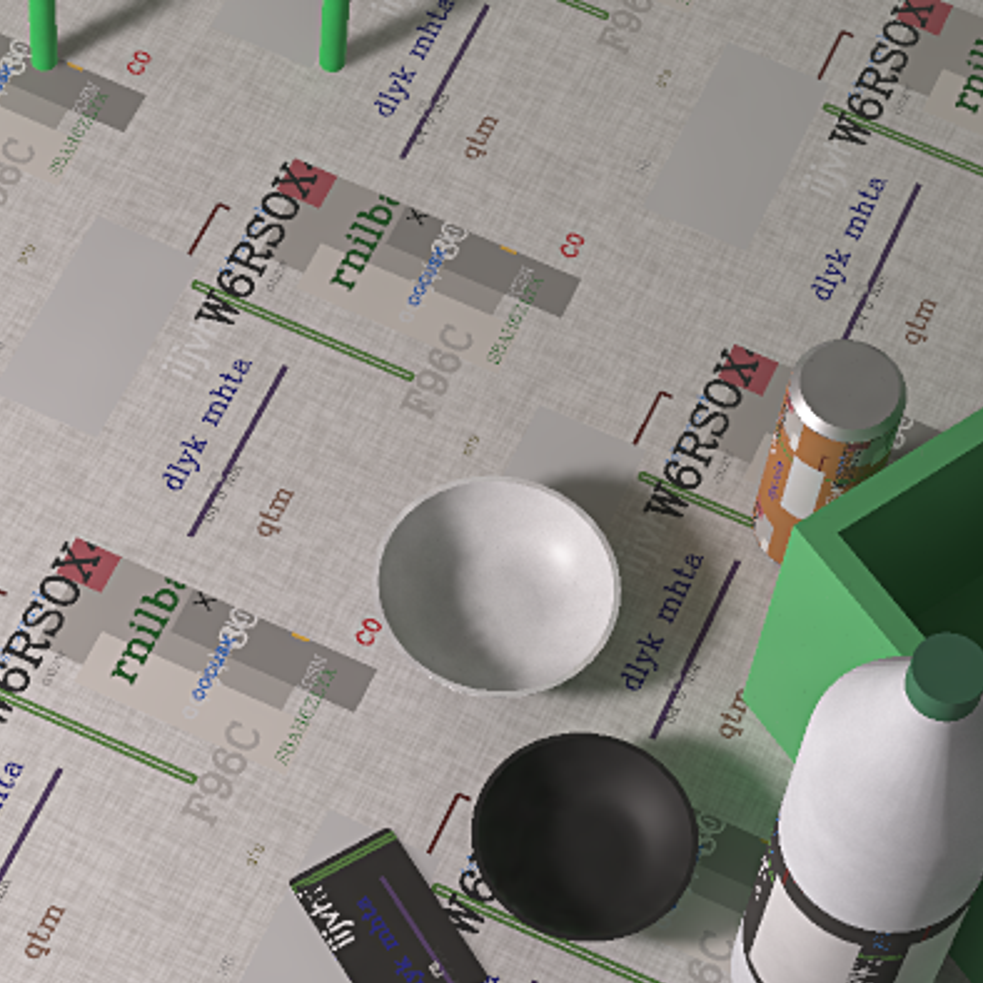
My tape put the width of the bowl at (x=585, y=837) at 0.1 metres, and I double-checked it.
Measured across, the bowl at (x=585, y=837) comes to 0.1 metres.
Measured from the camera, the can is 1.76 metres away.
